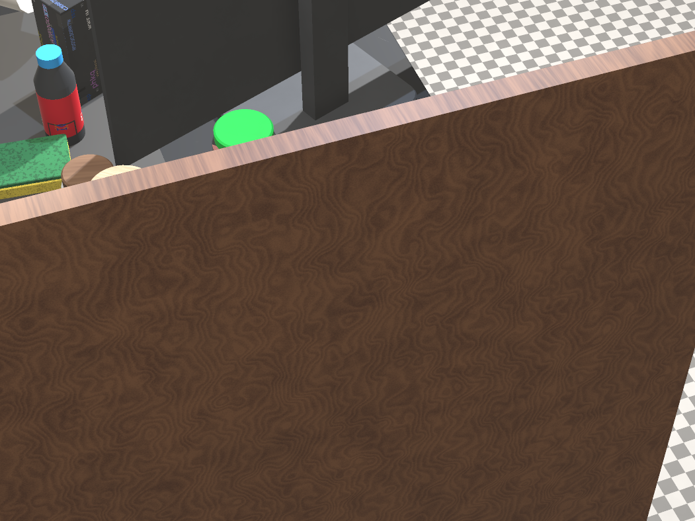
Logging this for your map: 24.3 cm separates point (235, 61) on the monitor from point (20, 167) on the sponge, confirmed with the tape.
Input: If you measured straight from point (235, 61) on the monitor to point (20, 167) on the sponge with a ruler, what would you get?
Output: 24.3 cm
